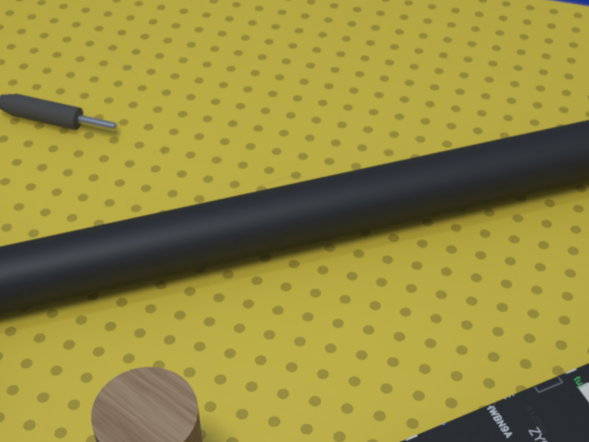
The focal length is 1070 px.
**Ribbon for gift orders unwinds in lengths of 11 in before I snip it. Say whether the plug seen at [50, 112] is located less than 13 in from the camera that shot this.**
no

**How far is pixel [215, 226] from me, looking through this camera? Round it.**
About 16 in from the camera.

